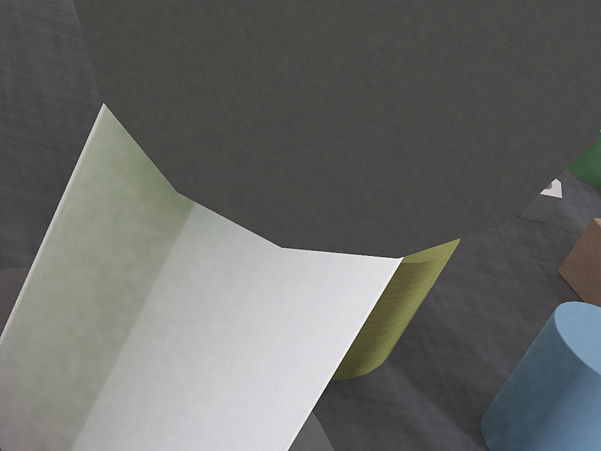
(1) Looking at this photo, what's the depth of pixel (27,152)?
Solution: Roughly 0.47 metres from the viewpoint.
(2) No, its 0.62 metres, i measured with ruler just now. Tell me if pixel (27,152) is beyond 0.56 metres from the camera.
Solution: Yes.
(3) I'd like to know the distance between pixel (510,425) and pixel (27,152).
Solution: I get 0.24 metres.
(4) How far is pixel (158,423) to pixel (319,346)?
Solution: 0.05 metres
